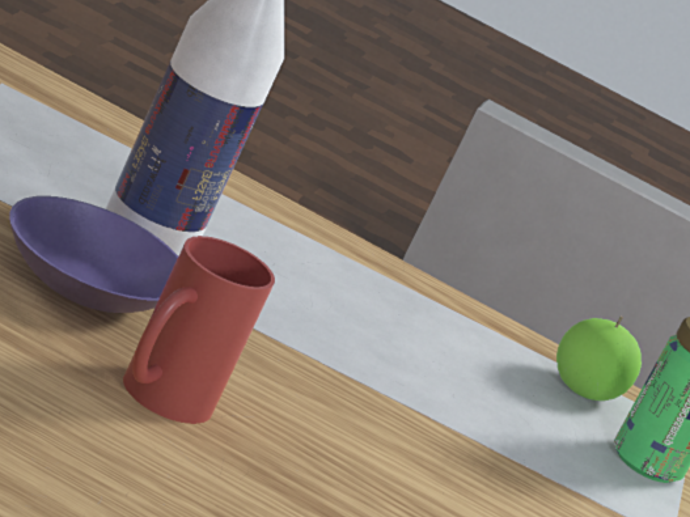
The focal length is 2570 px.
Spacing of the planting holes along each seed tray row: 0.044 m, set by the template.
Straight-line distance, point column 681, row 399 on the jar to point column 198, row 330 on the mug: 0.4 m.
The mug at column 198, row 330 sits 1.7 m from the camera.
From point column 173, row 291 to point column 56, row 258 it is 0.2 m.
